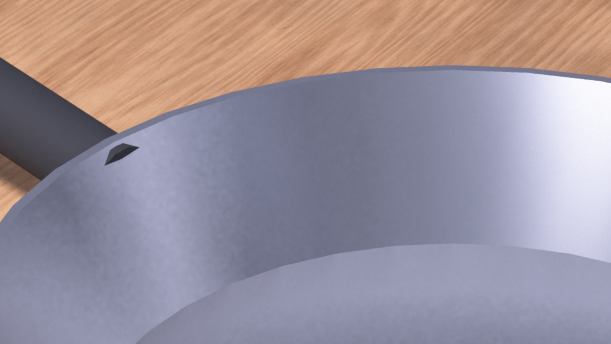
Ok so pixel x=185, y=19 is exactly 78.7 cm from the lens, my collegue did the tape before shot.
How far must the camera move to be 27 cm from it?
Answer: 51.7 cm.
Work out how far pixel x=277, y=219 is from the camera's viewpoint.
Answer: 66.9 cm.
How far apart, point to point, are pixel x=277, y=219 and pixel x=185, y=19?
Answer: 13.1 cm.
